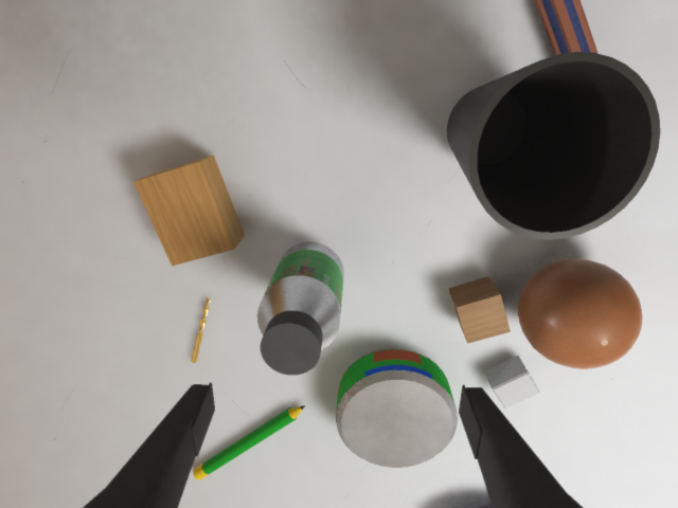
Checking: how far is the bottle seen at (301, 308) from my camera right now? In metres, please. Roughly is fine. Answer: 0.23 metres.
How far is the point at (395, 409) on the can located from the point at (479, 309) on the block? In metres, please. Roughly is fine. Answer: 0.09 metres.
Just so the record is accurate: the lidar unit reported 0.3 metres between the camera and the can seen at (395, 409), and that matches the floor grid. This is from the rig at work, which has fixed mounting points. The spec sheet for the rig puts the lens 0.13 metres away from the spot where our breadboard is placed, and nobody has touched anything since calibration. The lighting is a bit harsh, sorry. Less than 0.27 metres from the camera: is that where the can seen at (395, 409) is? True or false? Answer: False.
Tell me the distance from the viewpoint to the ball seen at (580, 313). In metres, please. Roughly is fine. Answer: 0.24 metres.
